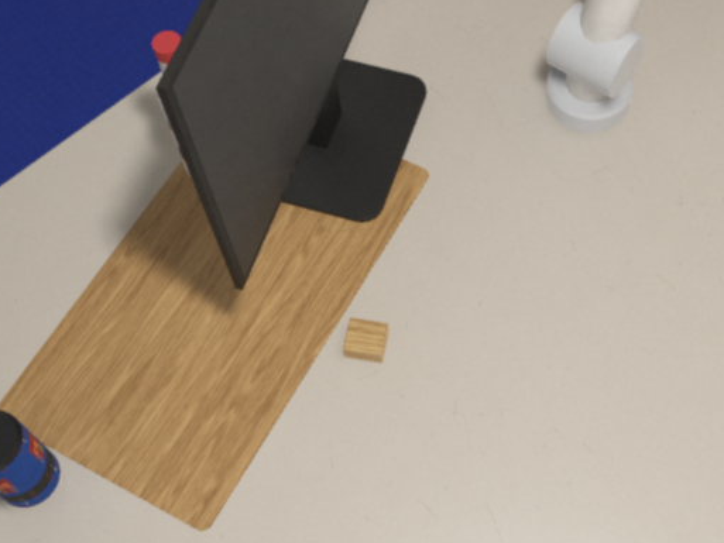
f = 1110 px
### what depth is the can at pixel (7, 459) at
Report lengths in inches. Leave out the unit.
42.4

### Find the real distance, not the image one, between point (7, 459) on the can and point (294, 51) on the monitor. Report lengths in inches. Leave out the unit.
18.9

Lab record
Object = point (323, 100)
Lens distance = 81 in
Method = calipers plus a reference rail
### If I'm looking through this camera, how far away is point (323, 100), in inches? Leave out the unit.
81

